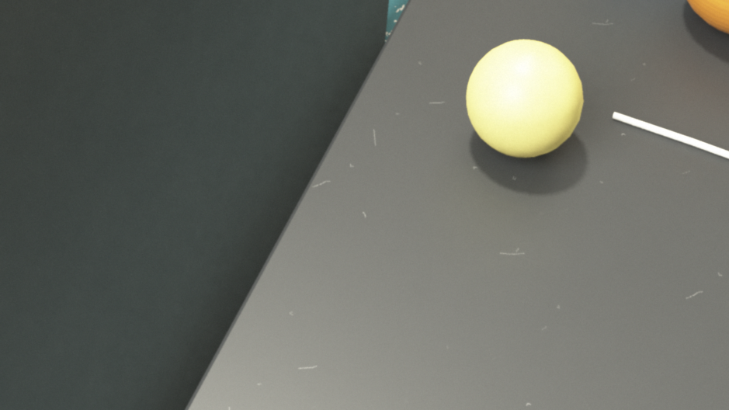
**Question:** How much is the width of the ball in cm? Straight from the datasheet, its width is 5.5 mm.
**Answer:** 5.5 mm can't be right. It looks like about 5.5 centimetres.

